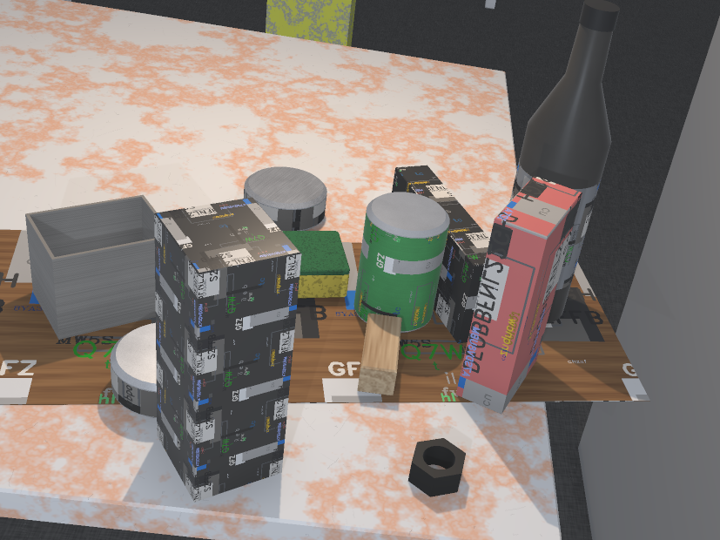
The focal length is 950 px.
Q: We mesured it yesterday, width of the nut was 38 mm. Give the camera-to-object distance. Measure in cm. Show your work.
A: Physical size: about 3.8 cm (given)
Edges: (411, 461), (461, 473)
Apparent size = sqrt((461 - 411)^2 + (473 - 461)^2) = 51 px
Distance = focal length * physical size / apparent size = 950 * 3.8 / 51 = 70.8 cm
